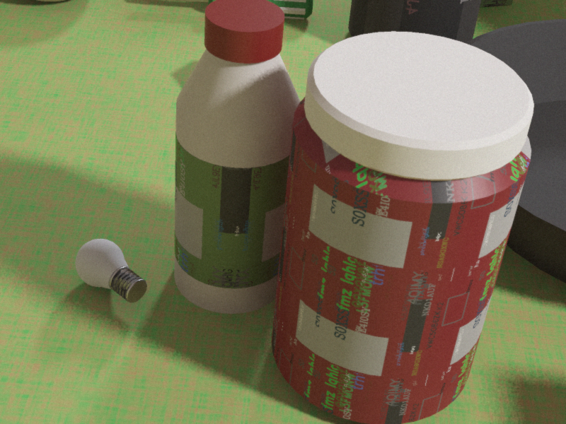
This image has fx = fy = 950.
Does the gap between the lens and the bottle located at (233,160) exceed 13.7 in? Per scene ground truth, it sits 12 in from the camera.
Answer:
Nope
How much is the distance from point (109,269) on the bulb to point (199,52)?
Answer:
I get 7.5 in.
